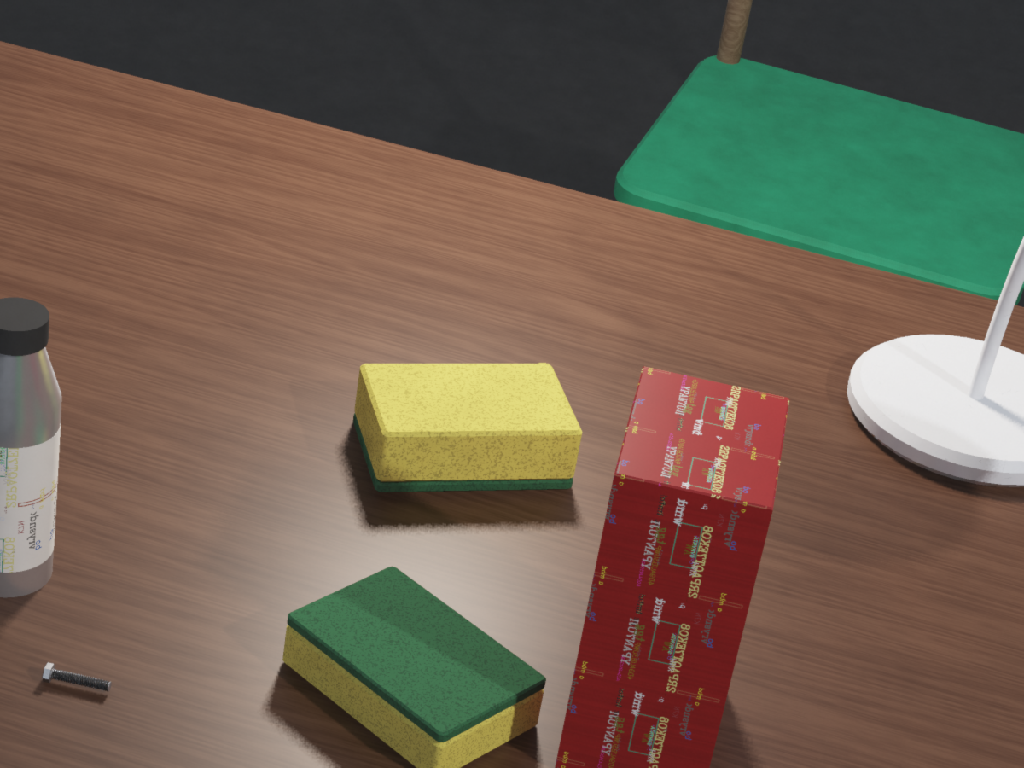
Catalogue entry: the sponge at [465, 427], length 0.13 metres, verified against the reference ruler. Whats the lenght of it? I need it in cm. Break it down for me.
True span = 13.0 cm (given)
Answer: 13.0 cm
